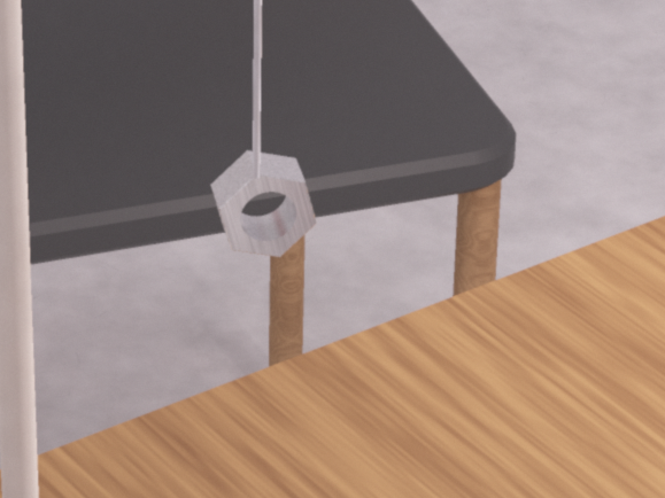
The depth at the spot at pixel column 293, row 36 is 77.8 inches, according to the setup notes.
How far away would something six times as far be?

466.8 inches

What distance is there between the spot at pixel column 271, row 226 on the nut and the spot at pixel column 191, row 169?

About 39.1 inches

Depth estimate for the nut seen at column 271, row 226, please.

About 32.8 inches

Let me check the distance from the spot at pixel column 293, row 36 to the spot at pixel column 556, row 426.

About 29.9 inches

